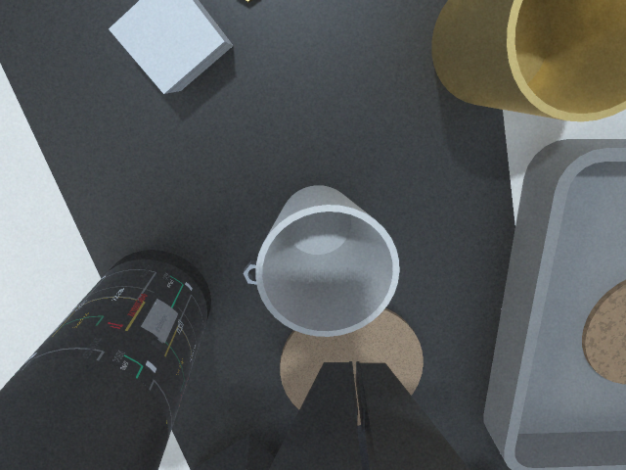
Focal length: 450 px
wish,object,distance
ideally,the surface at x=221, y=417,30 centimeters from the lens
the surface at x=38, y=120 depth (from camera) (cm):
25
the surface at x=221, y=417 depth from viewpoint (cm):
32
